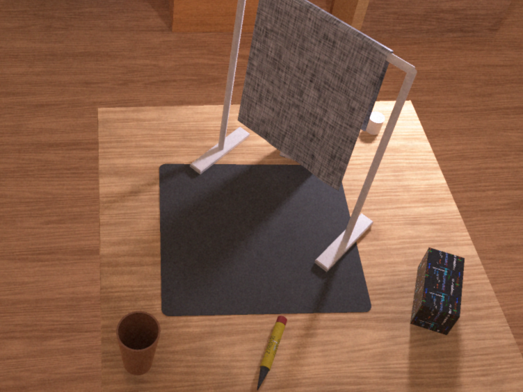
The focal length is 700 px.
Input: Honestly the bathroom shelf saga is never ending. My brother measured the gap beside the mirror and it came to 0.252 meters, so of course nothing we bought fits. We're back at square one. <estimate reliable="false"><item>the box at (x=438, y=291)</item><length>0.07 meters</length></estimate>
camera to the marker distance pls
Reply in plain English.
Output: The scene depth at the marker is 1.205 meters.
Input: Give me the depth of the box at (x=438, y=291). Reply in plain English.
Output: The depth of the box at (x=438, y=291) is 1.255 meters.
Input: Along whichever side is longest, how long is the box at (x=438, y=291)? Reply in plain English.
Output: The longest visible dimension of the box at (x=438, y=291) is 0.145 meters.
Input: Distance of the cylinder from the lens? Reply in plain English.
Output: In camera coordinates, the cylinder has a depth of 1.579 meters.
